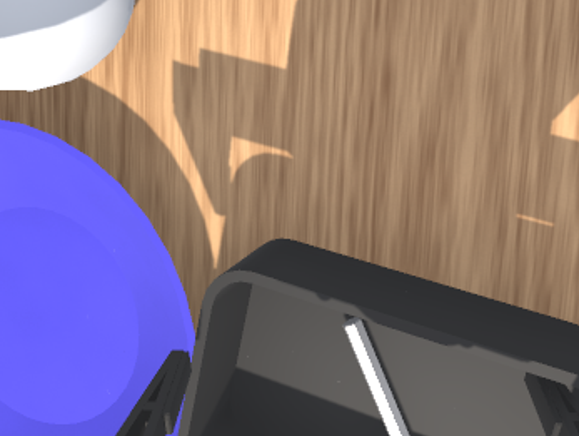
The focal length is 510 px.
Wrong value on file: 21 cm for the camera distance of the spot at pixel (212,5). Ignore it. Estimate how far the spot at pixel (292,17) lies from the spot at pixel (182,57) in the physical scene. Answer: 4.2 cm.
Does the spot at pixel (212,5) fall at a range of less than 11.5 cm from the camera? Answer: Nope.
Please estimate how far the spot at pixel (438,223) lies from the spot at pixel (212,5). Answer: 10.4 cm.
